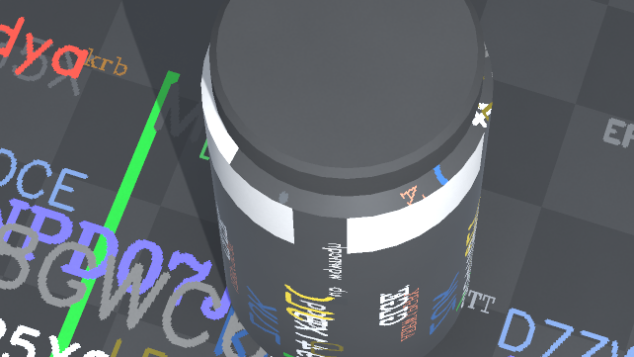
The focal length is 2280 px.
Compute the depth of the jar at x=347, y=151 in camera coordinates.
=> about 0.573 metres
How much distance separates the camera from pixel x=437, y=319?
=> about 0.686 metres
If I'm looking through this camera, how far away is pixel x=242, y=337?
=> about 0.716 metres
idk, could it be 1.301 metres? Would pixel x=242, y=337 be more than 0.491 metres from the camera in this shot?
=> yes
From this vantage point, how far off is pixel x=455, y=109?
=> about 0.577 metres
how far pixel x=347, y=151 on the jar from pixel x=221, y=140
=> about 0.039 metres
